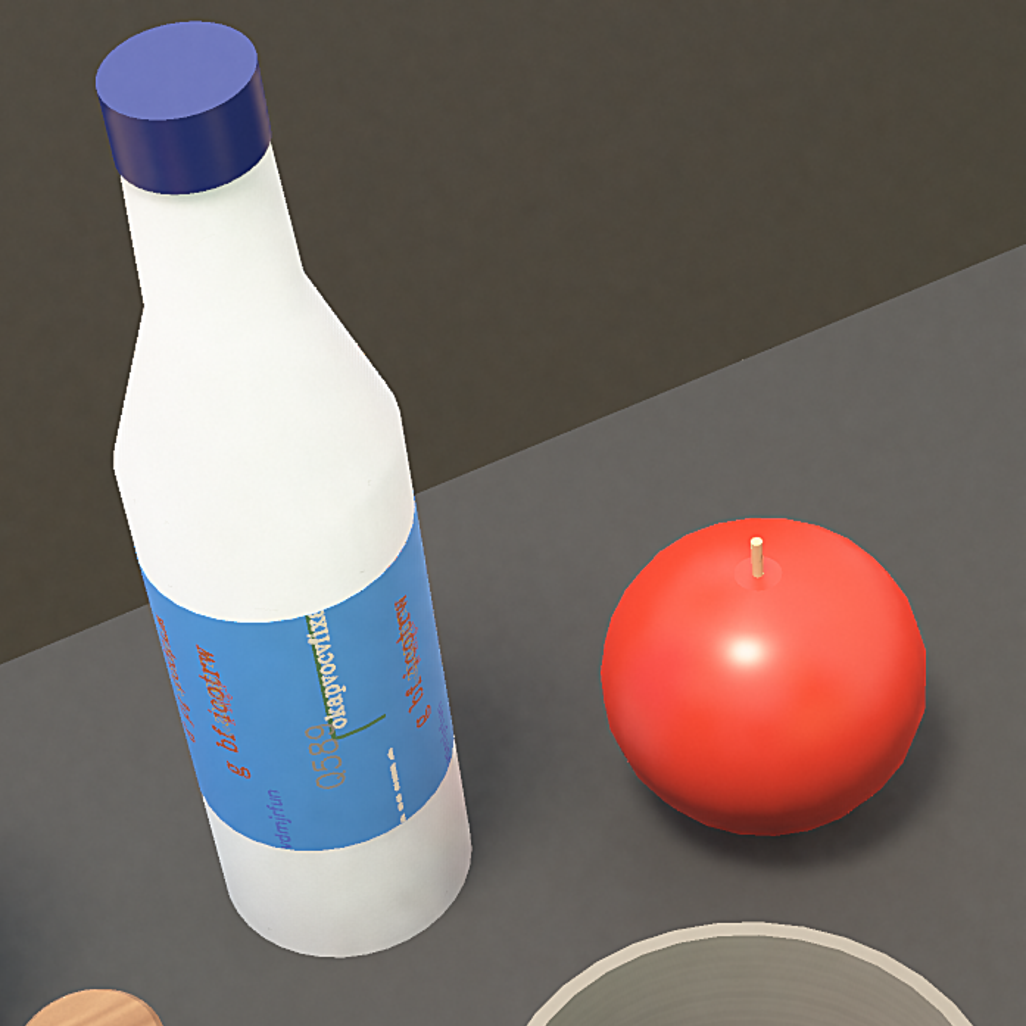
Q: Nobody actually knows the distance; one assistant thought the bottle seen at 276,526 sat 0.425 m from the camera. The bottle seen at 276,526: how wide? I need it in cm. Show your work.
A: Distance ≈ 56.8 cm
Endpoints: (126, 513), (408, 464)
Apparent size = √((408 − 126)² + (513 − 464)²) = 286 px
Focal length ≈ 2790 px
Physical size = distance × apparent size ÷ focal length = 56.8 × 286 ÷ 2790 = 5.8 cm
